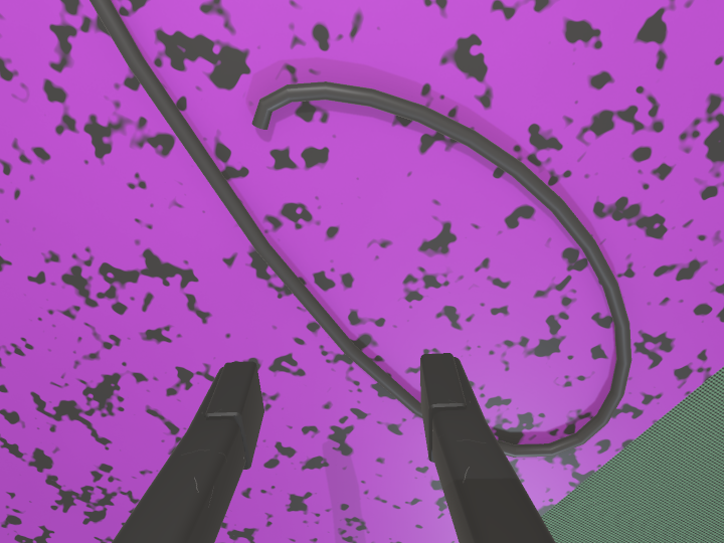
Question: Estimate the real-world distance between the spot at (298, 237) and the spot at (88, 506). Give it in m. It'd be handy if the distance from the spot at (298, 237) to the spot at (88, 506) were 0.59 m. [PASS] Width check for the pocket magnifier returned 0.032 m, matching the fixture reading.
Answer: 0.2

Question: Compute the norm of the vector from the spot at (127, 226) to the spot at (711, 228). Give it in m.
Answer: 0.22

